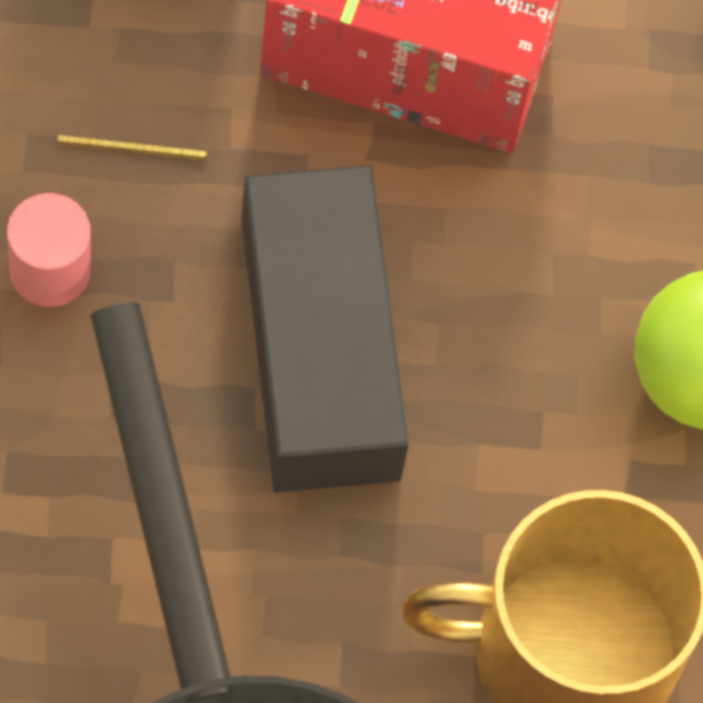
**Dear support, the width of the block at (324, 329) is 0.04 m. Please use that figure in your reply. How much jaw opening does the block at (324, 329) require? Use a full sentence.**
In reality, the block at (324, 329) is 0.04 m wide.

